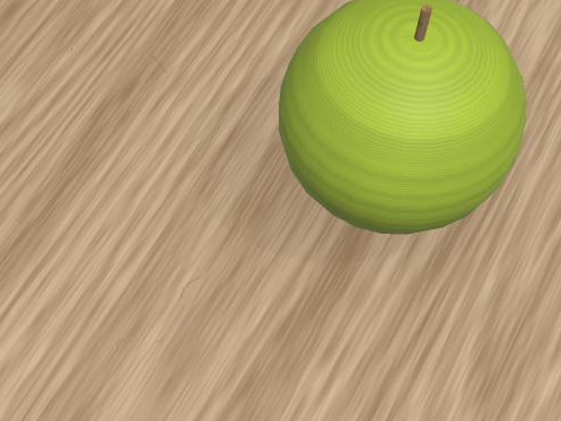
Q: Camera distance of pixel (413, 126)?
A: 272 mm
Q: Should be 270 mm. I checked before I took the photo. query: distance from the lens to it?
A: 270 mm
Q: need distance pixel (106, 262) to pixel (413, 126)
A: 91 mm
